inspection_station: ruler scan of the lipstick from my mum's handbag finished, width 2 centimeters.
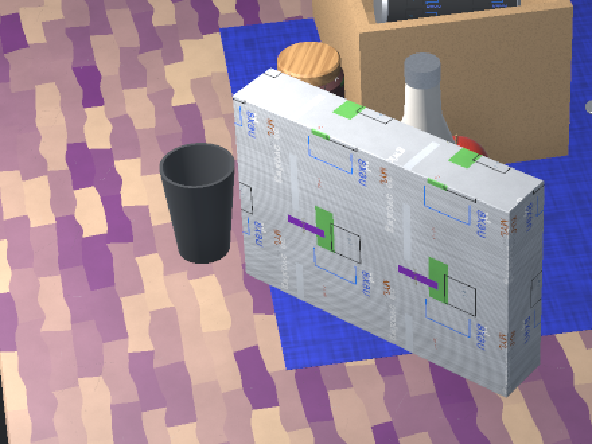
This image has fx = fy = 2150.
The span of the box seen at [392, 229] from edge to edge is 29 centimeters.
